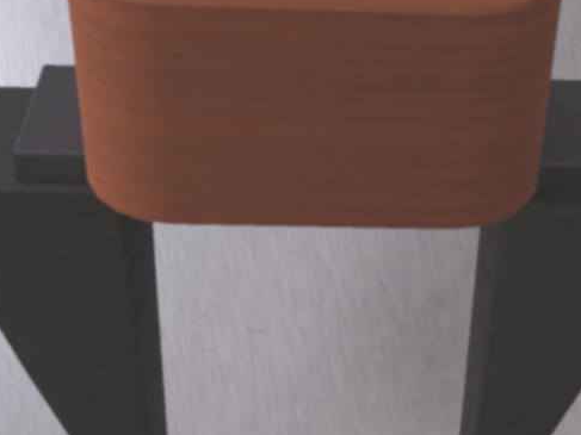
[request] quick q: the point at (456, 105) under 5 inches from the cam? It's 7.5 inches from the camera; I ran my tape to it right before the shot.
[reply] Nope.
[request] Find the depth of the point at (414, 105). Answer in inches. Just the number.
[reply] 7.5
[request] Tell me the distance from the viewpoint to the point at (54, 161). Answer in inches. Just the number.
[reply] 8.8
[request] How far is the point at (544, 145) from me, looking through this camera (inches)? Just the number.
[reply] 8.8
